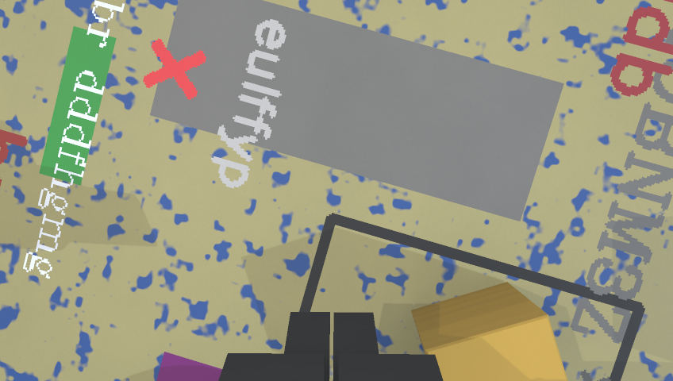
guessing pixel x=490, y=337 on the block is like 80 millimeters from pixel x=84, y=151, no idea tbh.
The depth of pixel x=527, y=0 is 149 millimeters.
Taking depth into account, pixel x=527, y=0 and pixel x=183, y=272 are 151 millimeters apart.
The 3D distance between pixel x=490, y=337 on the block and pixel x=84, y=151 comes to 148 millimeters.
